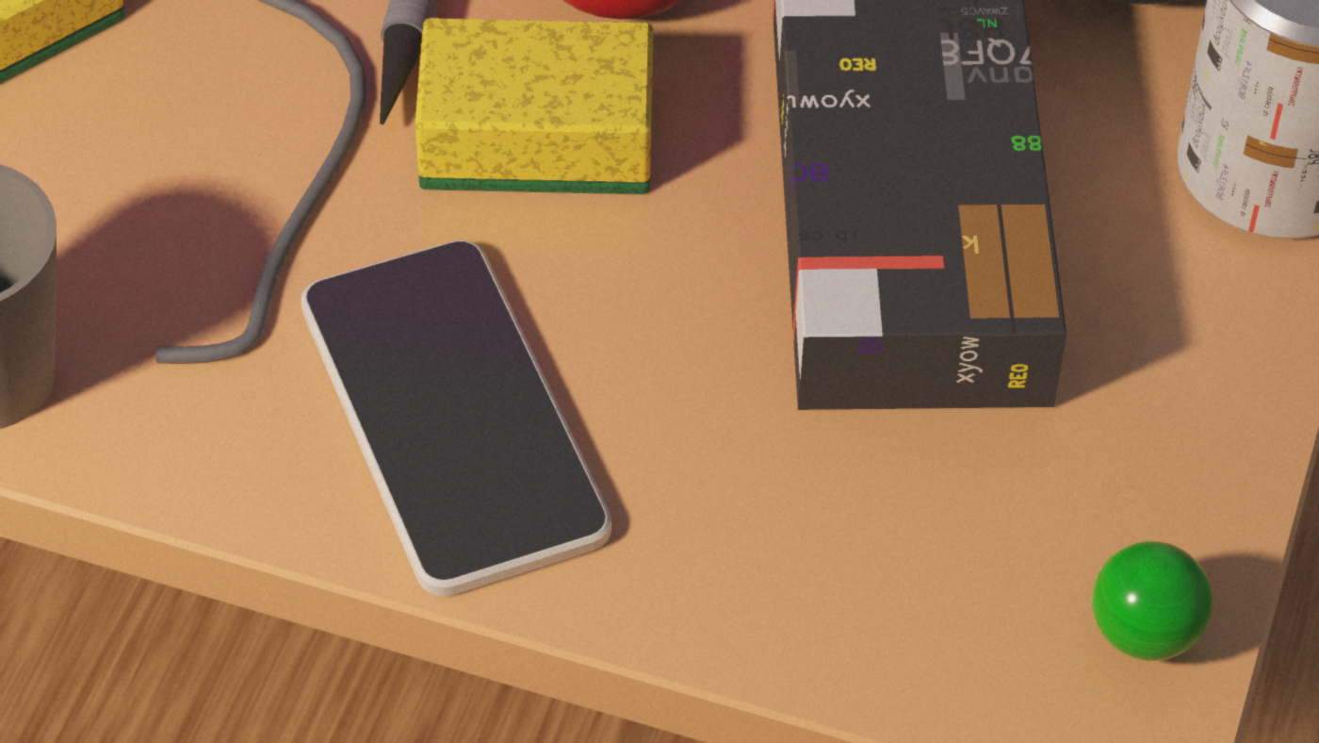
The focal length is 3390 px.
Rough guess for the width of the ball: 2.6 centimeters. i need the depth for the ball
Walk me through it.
Physical span ≈ 3.9 cm
Edge pixels: (1092, 601), (1212, 601)
Span in pixels = 1212 − 1092 = 120 px
Distance from the camera = focal length × physical span ÷ span in pixels = 3390 × 3.9 ÷ 120 = 110.2 cm
